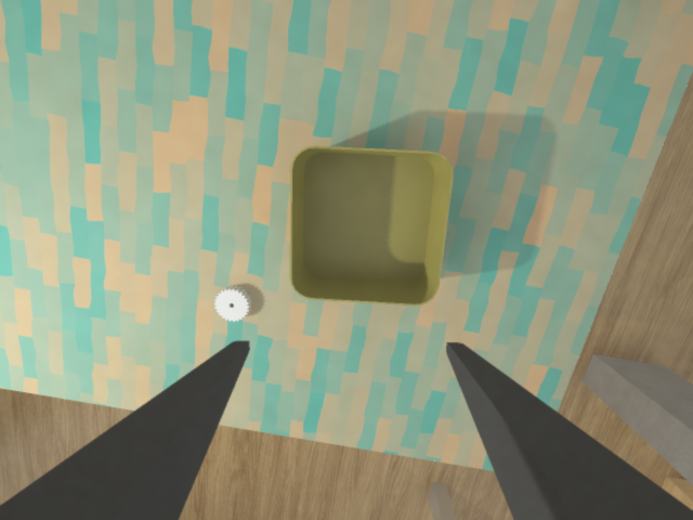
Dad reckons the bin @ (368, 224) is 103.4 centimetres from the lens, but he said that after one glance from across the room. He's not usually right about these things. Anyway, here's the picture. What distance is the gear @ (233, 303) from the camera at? 50 centimetres
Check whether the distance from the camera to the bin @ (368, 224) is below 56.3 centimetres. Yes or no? Yes
